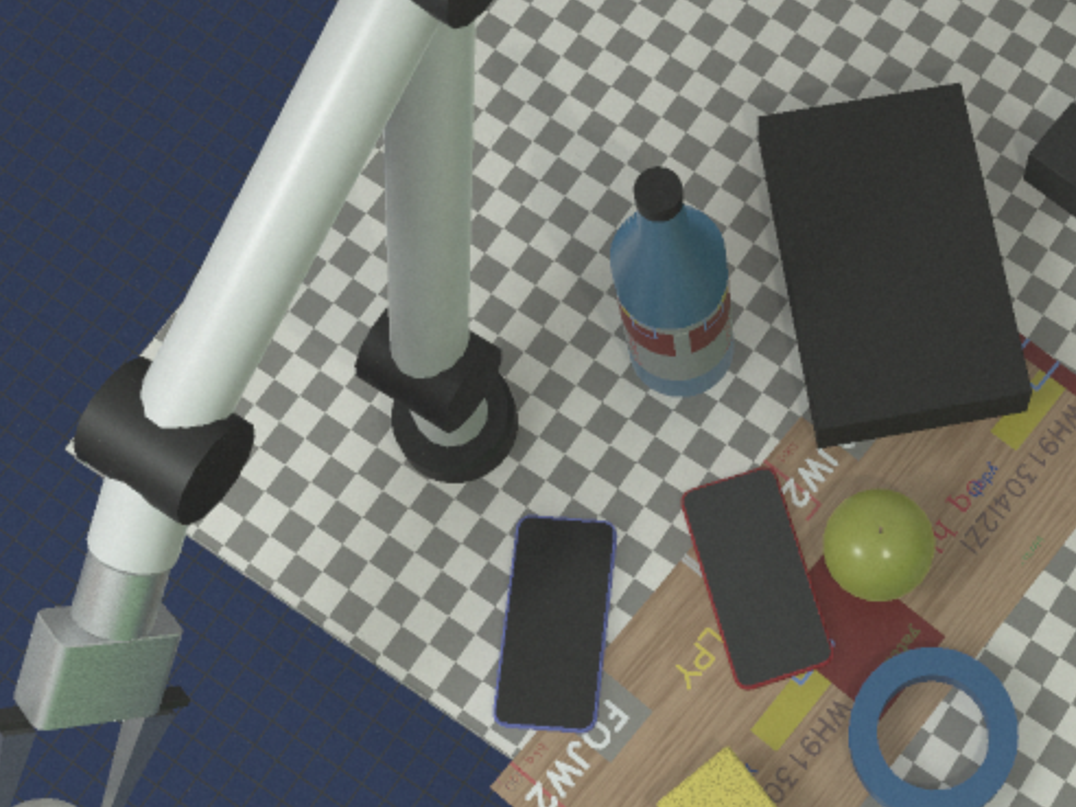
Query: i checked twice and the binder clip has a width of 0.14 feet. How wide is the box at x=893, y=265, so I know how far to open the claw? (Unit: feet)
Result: Approx. 0.5 feet
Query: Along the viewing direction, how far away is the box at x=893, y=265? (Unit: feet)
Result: Approx. 5.6 feet
